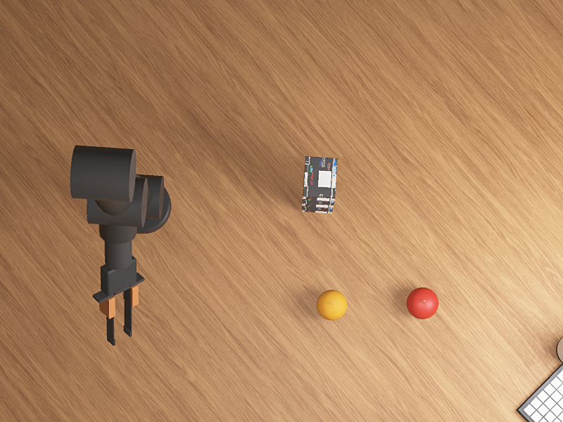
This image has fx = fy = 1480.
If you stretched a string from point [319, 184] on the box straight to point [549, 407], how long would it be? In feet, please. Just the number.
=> 2.1
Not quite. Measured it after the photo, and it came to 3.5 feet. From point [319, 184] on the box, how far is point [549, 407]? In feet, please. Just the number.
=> 3.5
